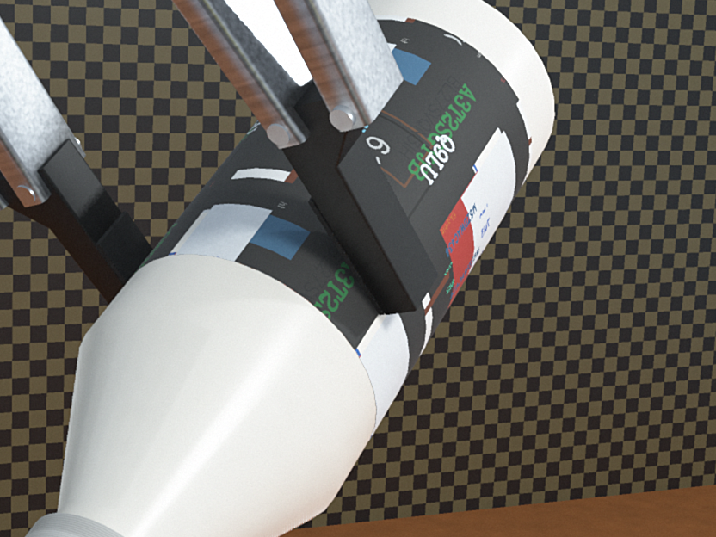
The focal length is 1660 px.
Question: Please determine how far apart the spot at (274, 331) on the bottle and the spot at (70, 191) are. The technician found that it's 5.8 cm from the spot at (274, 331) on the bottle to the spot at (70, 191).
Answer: The stated value is 5.8 cm.

